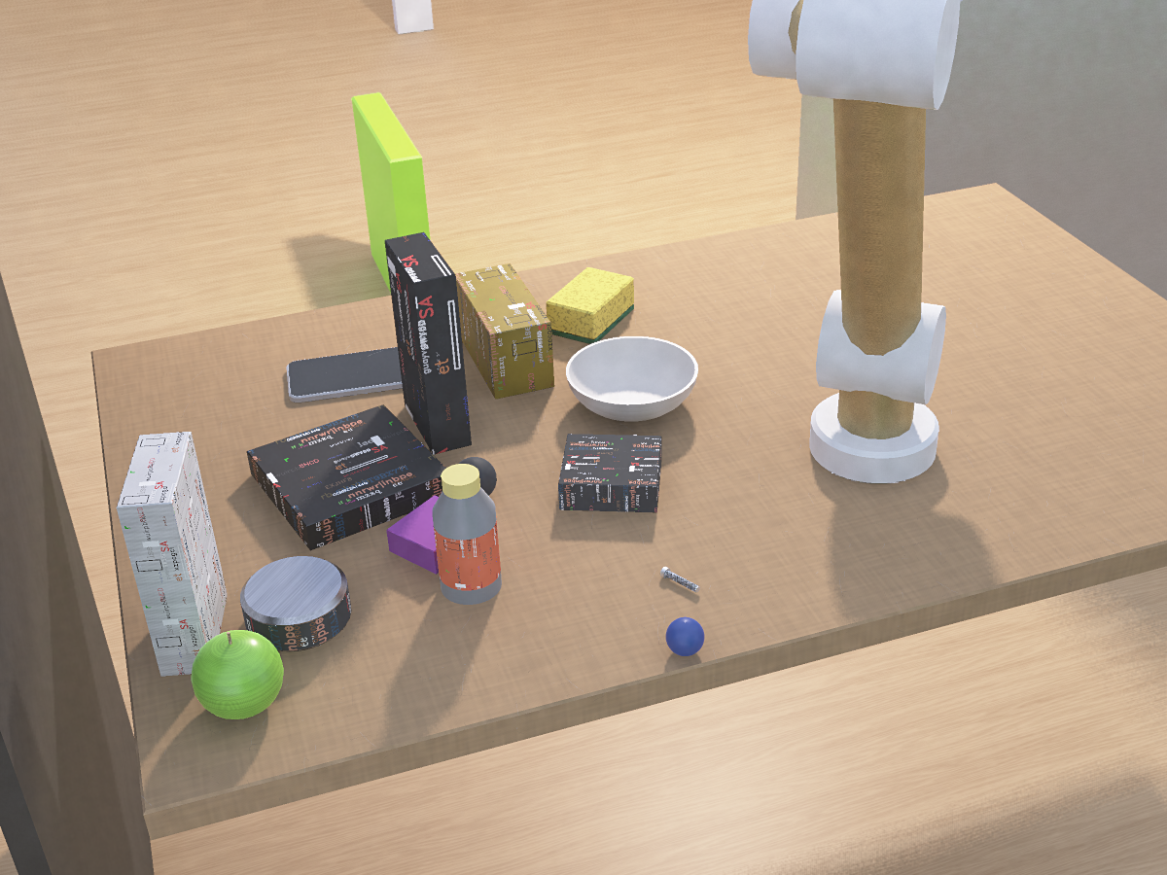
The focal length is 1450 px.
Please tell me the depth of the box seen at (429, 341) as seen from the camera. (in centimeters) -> 130.5 centimeters.
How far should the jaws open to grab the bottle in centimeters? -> 4.9 centimeters.
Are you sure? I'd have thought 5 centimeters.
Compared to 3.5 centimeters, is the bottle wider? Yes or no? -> Yes.
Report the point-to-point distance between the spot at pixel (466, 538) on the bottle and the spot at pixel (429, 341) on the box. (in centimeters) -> 23.2 centimeters.
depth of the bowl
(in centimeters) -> 146.1 centimeters.
